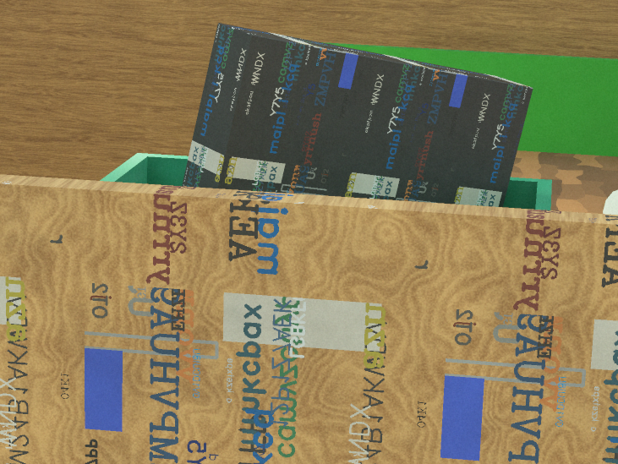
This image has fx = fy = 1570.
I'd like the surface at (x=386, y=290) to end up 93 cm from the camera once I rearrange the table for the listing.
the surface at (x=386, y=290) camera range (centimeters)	75
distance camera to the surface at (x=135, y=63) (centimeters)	455
